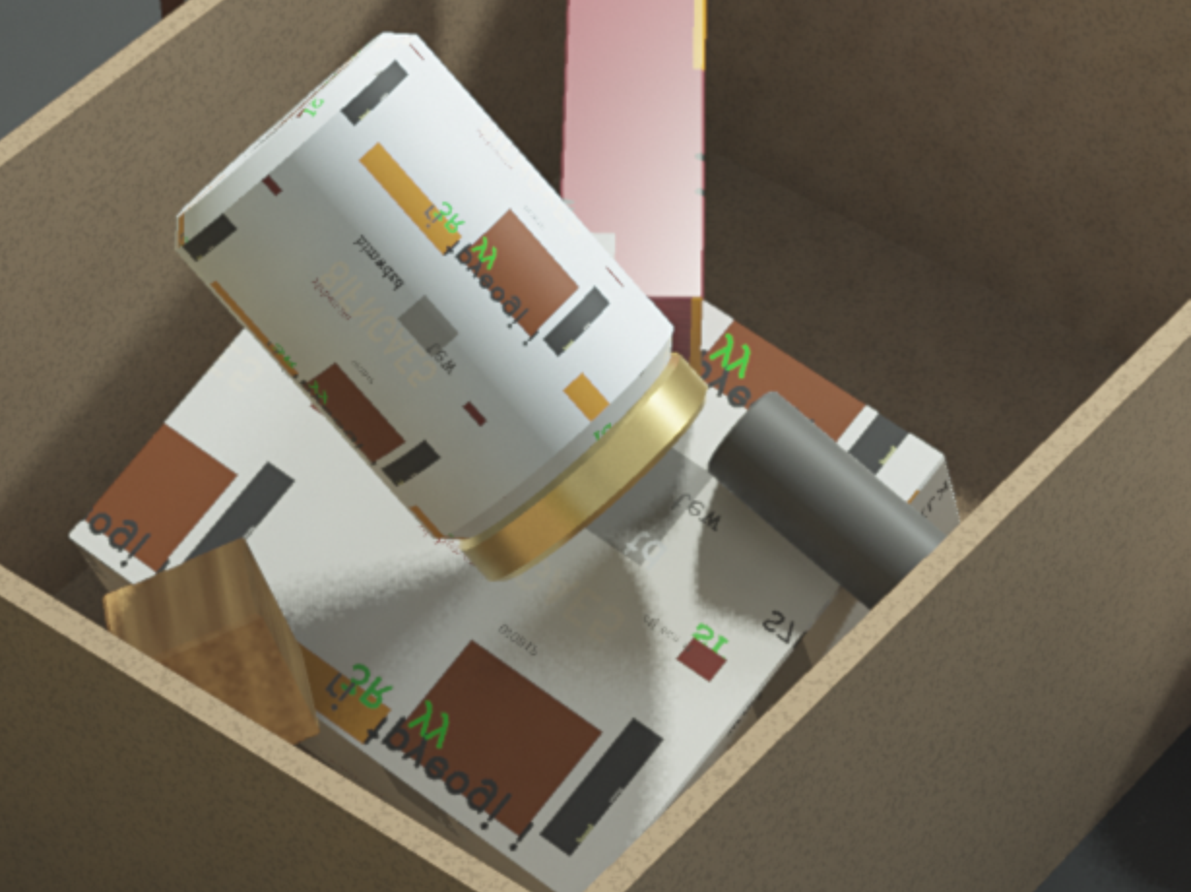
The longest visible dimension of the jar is 13 centimeters.
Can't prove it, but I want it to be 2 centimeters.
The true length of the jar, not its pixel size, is 13 centimeters.
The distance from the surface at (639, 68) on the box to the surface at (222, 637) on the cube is 21 centimeters.
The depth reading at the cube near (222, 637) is 114 centimeters.
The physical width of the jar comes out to 8 centimeters.
